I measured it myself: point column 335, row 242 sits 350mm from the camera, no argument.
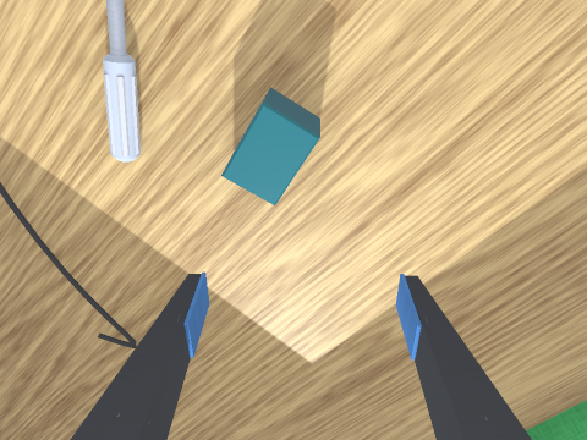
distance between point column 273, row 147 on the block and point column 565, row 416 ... 413mm
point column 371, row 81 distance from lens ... 288mm
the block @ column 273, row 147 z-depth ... 264mm
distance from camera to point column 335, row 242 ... 350mm
